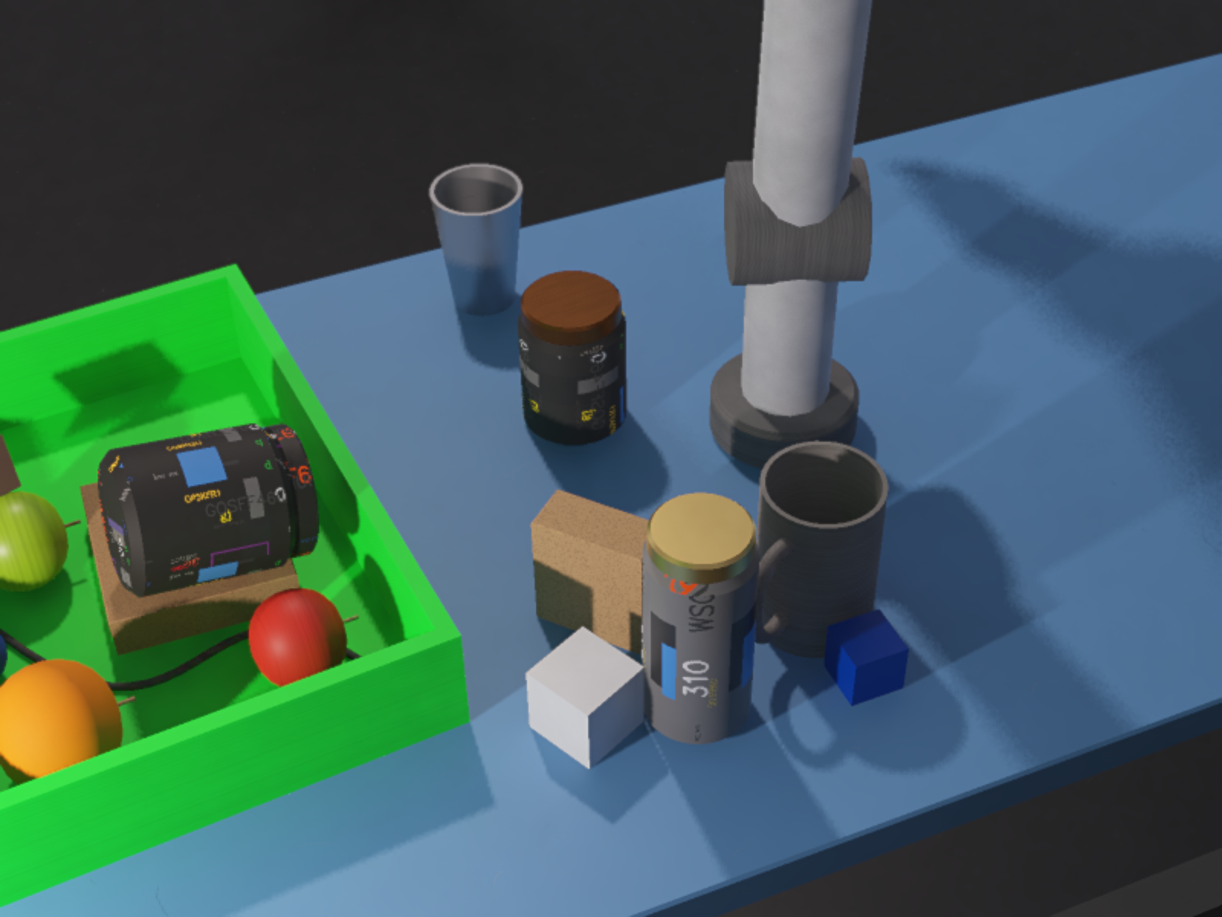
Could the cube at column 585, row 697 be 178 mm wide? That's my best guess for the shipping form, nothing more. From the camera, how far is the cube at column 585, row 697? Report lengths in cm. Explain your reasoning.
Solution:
True size ≈ 7.0 cm
Edges: (539, 662), (633, 730)
Size in pixels = √((633 − 539)² + (730 − 662)²) = 116 px
Focal length ≈ 1800 px
Distance = focal length × true size / size in pixels = 1800 × 7.0 / 116 = 108.6 cm
